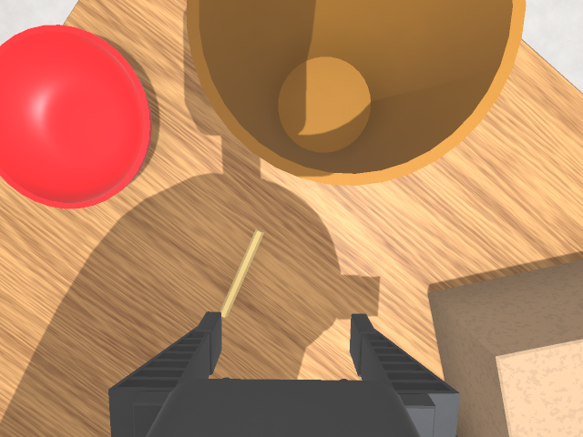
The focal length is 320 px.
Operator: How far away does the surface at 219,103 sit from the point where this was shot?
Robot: 8 centimetres.
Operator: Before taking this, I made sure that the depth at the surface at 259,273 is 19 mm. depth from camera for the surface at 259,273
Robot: It looks closer to 19.2 centimetres, so I'd double-check that 19 mm.
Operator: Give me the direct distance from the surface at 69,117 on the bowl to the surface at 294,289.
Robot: 16 centimetres.
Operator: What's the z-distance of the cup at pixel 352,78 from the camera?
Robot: 17.2 centimetres.
